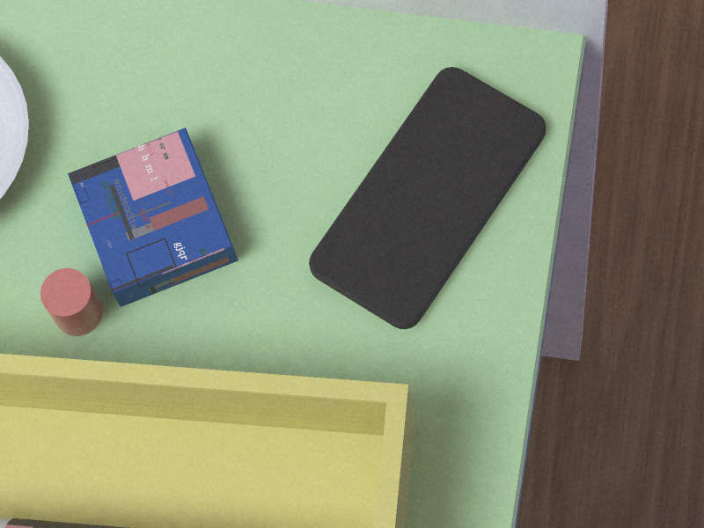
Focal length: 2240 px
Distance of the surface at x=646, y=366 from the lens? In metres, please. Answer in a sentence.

Seen from the camera, the surface at x=646, y=366 lies at a depth of 1.95 m.

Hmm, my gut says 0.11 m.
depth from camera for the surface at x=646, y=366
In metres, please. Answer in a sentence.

The camera is separated from the surface at x=646, y=366 by 1.95 m.

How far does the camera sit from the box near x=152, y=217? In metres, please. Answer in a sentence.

Along the camera's viewing axis, the box near x=152, y=217 is 1.28 m out.

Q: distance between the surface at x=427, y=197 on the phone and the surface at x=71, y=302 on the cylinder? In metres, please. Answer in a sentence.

The straight-line distance between the surface at x=427, y=197 on the phone and the surface at x=71, y=302 on the cylinder is 0.21 m.

